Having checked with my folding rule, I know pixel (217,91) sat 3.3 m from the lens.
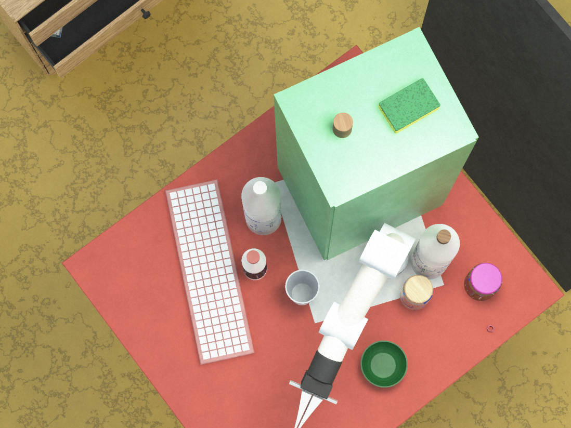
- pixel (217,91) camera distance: 3.3 m
